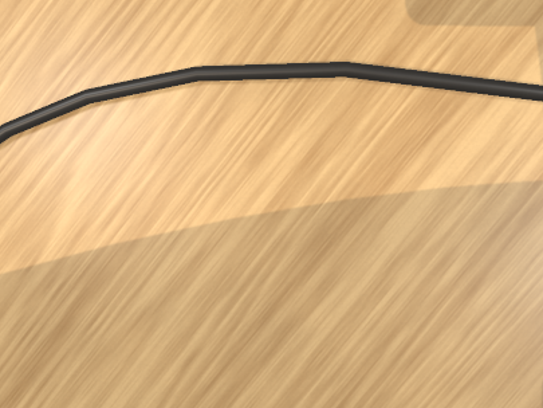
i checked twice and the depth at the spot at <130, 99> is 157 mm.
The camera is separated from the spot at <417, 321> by 153 mm.
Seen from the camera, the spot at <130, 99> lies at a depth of 157 mm.
